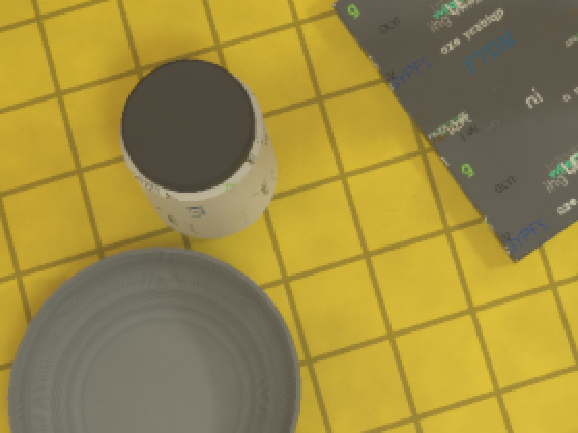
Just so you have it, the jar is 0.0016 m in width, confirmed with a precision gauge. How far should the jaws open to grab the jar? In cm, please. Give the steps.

0.0016 m can't be right, so I'll go by the picture.
Distance from the camera ≈ 133.3 cm
Edge pixels: (137, 179), (261, 117)
Size in the image = √((261 - 137)² + (179 - 117)²) = 139 px
Focal length ≈ 2380 px
True size = distance from the camera × size in the image / focal length = 133.3 × 139 / 2380 = 7.8 cm
